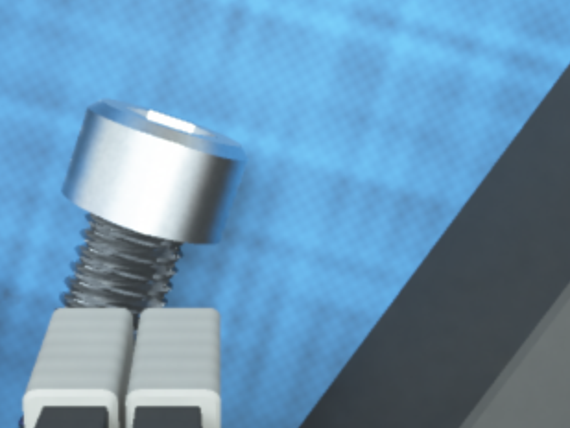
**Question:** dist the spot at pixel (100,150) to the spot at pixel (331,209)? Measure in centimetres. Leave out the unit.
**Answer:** 4.3

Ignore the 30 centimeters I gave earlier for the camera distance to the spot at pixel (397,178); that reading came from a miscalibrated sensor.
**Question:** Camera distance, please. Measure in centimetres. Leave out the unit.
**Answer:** 15.7

